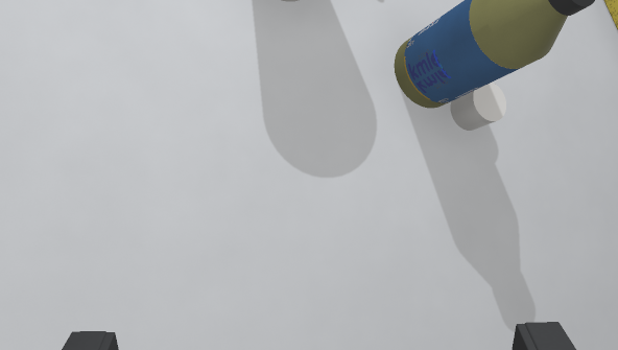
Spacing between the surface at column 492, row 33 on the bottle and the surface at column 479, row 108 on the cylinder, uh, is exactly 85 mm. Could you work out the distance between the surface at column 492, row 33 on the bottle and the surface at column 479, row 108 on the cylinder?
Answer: Straight line: 85 mm.
